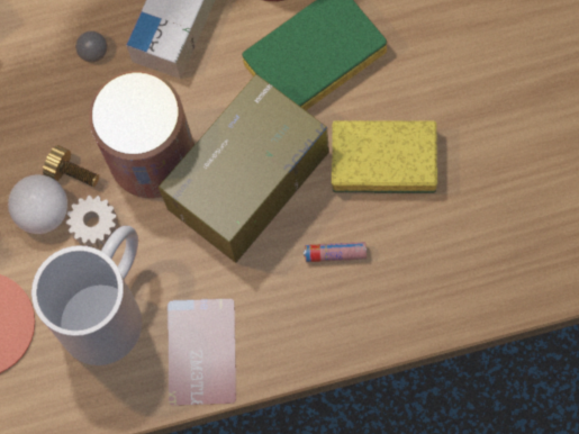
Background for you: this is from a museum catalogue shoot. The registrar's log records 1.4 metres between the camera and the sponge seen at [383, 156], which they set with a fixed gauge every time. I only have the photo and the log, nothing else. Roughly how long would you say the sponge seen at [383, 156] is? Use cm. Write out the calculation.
Depth ≈ 140.0 cm, as given
Opposite edges: (332, 156), (436, 156)
Size in the image = 436 - 332 = 104 px
Focal length ≈ 1700 px
Physical size = depth × size in the image / focal length = 140.0 × 104 / 1700 = 8.6 cm
